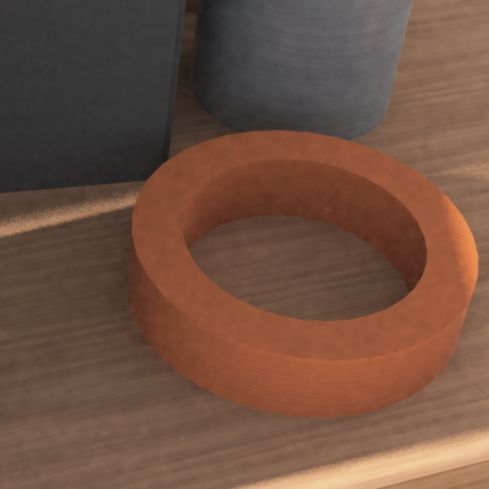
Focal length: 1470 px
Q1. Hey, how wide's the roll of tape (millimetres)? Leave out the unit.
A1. 104

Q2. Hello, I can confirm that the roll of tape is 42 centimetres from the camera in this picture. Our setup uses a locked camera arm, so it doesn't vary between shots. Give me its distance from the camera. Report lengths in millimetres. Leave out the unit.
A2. 420

